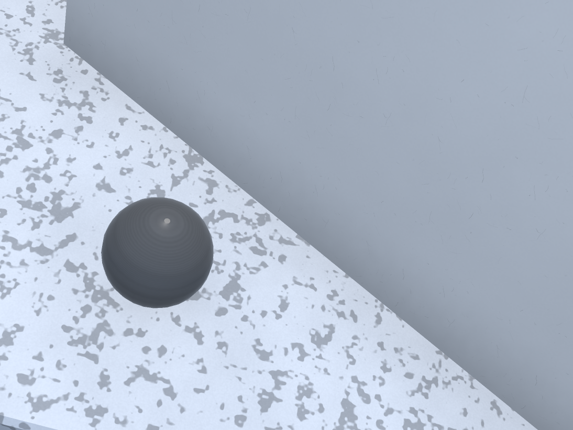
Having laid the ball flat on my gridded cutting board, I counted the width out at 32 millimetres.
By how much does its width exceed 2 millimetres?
30 millimetres
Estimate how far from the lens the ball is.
207 millimetres
